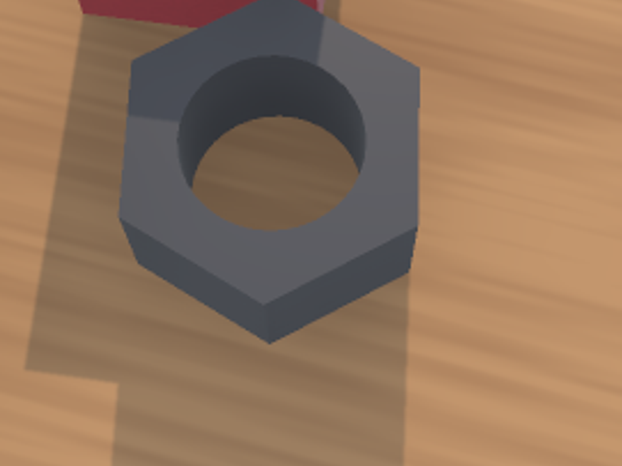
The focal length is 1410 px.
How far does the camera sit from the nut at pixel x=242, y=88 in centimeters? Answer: Approximately 19.6 cm.
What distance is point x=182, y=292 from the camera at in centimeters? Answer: Approximately 19.9 cm.
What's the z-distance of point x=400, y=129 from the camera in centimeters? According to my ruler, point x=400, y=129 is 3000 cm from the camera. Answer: About 18.4 cm, going by the photo. Is 3000 cm a typo?
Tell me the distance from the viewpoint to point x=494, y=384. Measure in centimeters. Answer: Approximately 19.4 cm.
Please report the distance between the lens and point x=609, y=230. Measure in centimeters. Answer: Approximately 20.1 cm.
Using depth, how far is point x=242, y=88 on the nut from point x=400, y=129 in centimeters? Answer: Approximately 2.5 cm.
